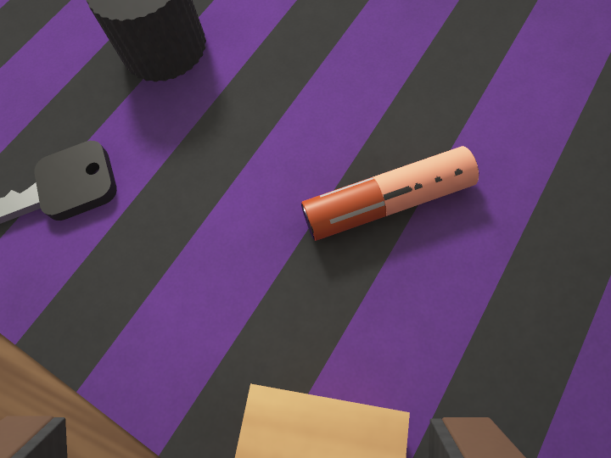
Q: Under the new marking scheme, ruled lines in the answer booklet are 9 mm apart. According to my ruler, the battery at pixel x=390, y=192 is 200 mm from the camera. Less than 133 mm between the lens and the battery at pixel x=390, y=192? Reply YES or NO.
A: NO
